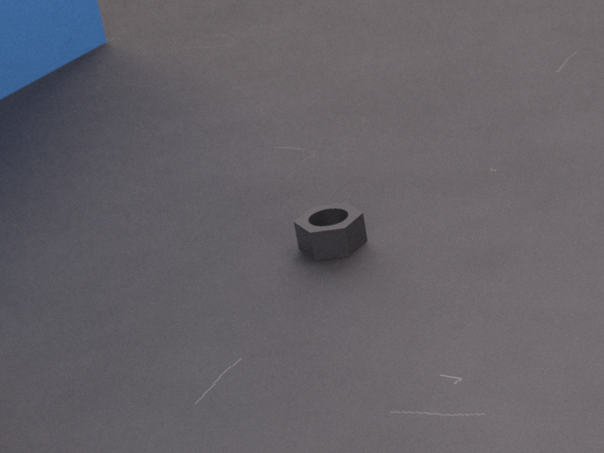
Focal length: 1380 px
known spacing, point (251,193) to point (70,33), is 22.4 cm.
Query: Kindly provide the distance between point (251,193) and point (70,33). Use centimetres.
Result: Straight line: 22.4 cm.
